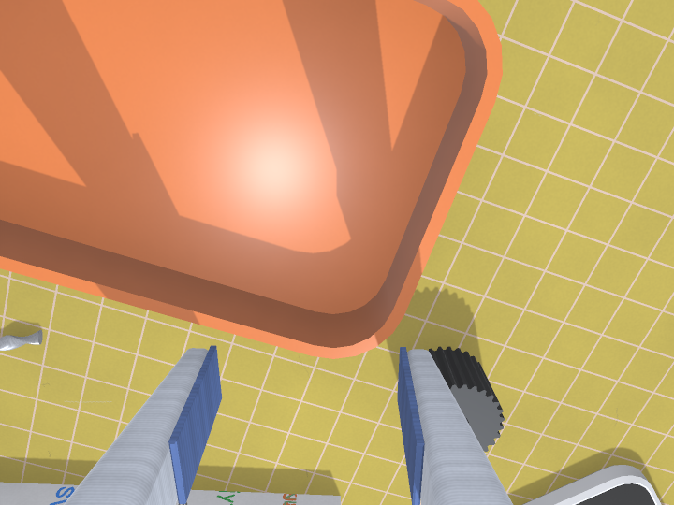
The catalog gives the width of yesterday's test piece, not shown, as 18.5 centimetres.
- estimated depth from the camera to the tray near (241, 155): 14 centimetres
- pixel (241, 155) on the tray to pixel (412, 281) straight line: 5.6 centimetres
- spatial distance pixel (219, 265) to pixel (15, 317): 6.7 centimetres
